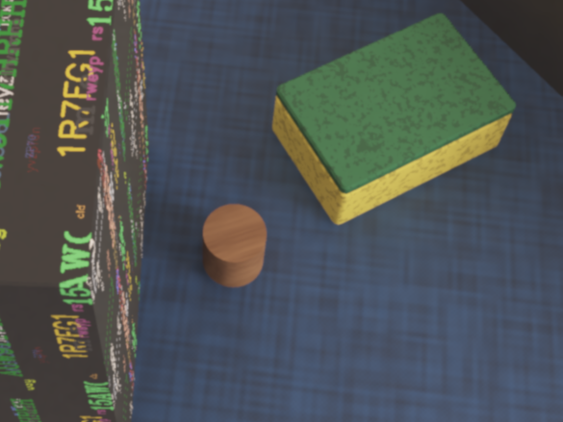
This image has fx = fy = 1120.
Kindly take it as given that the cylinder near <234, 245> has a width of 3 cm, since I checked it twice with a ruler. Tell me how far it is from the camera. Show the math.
Real span ≈ 3.0 cm, as given
Edges: (203, 244), (265, 246)
Span in the image = √((265 − 203)² + (246 − 244)²) = 62 px
Distance from the camera = focal length × real span / span in the image = 1120 × 3.0 / 62 = 54.2 cm
